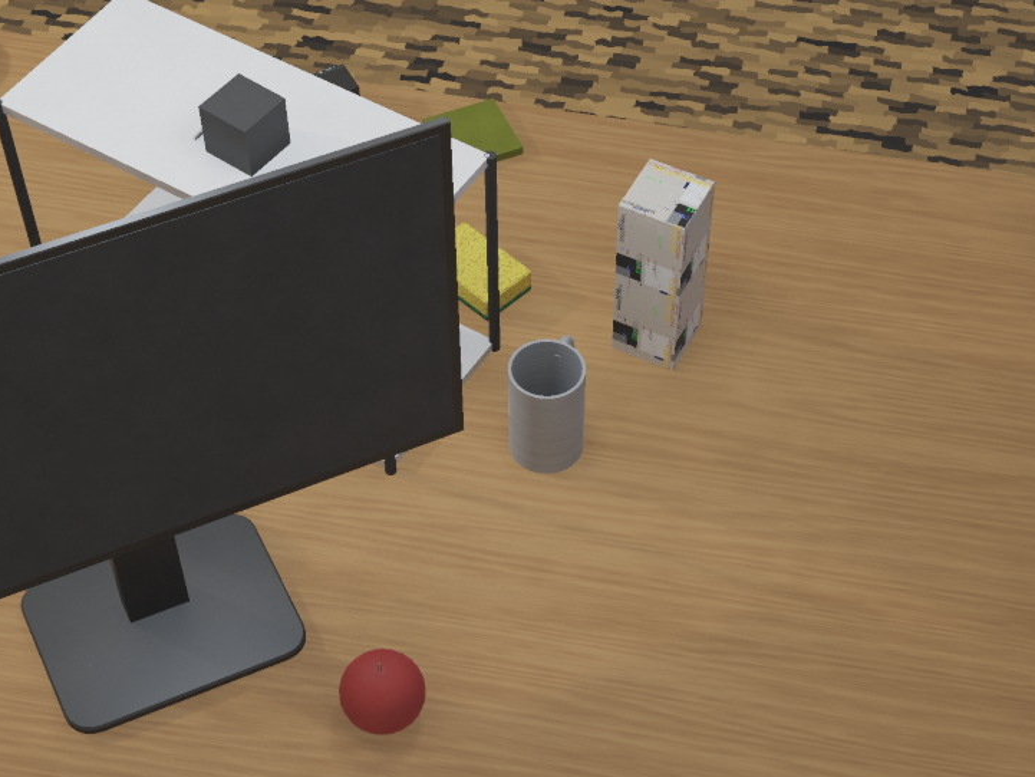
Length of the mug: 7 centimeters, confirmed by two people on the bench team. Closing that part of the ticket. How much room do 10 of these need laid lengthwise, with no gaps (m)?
0.7 metres.

